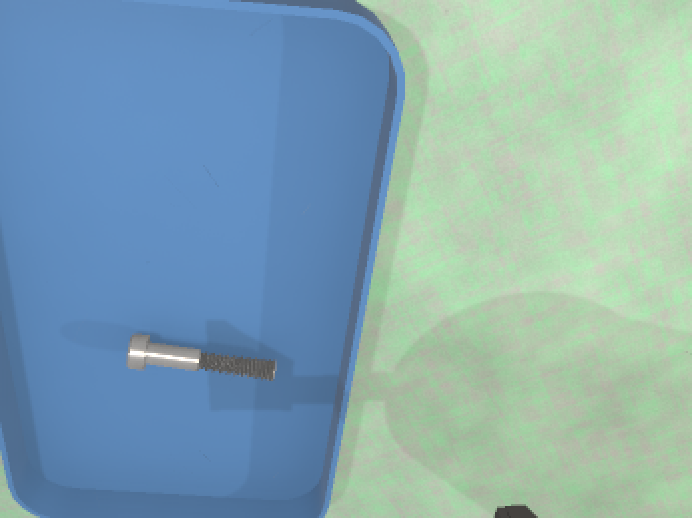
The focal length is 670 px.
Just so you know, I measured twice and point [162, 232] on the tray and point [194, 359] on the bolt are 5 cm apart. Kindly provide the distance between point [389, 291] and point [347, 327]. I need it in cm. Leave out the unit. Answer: 2
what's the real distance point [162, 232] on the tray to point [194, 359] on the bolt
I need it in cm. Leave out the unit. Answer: 5
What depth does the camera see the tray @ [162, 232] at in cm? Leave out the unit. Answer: 22.5
